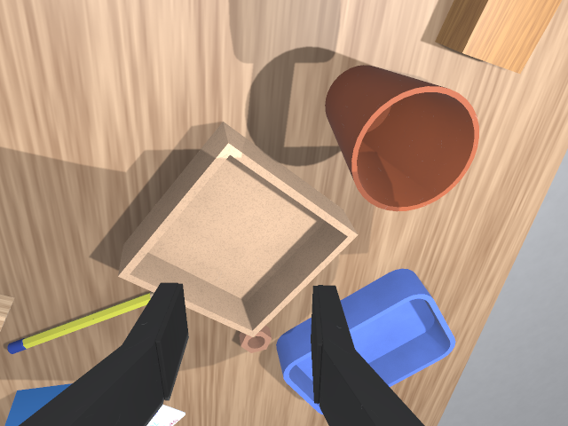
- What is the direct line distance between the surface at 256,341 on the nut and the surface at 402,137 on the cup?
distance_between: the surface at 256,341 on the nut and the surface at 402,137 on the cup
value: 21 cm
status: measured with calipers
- 21 cm.
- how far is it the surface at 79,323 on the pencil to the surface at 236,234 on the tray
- About 13.3 cm.
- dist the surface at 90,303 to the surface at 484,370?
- About 202.1 cm.
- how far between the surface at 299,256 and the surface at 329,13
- About 16.5 cm.
